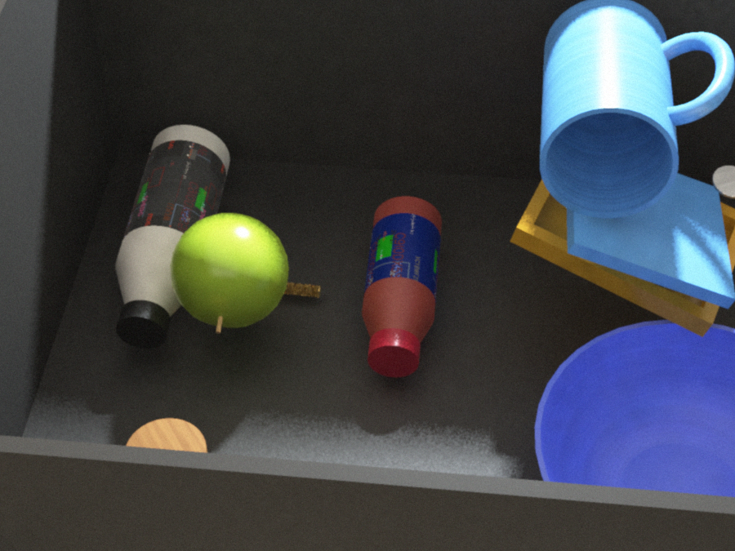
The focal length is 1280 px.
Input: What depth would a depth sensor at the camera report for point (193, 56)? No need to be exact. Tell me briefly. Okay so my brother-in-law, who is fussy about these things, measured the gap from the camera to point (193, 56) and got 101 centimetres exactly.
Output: The range from the camera to point (193, 56) is 101 centimetres.
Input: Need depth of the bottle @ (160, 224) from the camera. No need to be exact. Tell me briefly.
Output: The bottle @ (160, 224) is at a depth of 95 centimetres.
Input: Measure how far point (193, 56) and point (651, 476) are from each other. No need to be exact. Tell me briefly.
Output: The straight-line distance between point (193, 56) and point (651, 476) is 47 centimetres.
